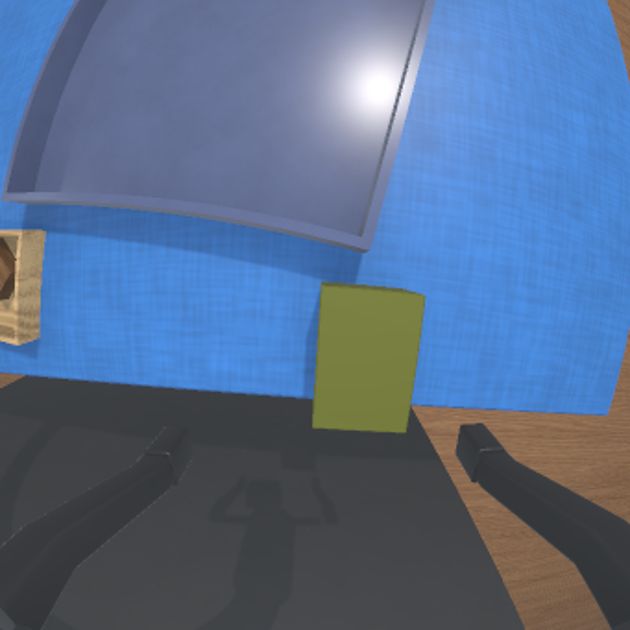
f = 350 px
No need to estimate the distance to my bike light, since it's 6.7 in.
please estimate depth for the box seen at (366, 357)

6.6 in.

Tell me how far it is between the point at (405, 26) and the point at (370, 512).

23.2 in.

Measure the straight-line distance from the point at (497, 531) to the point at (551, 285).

52.7 in.

